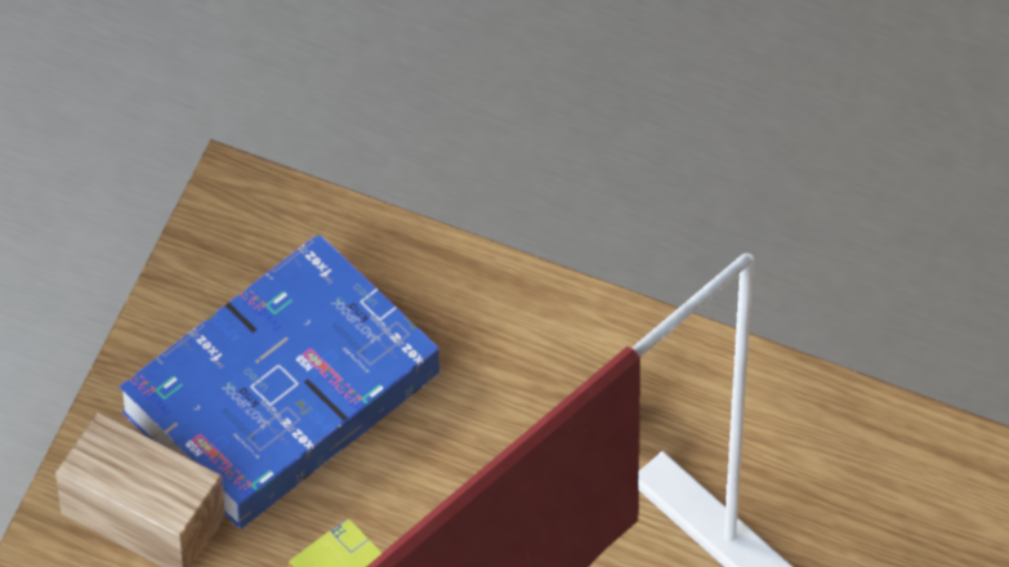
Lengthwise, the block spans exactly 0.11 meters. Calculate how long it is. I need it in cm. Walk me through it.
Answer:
True size ≈ 11.0 cm (your figure)
There's nothing to calculate: the length is 11.0 cm.
